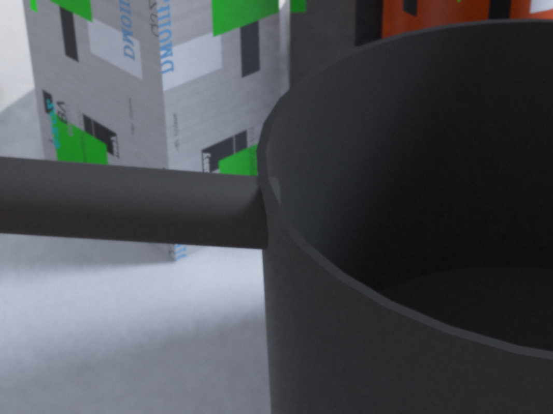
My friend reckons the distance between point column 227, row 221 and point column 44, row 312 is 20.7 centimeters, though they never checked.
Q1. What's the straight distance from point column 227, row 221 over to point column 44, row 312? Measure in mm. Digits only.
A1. 167

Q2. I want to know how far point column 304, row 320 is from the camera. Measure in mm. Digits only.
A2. 322

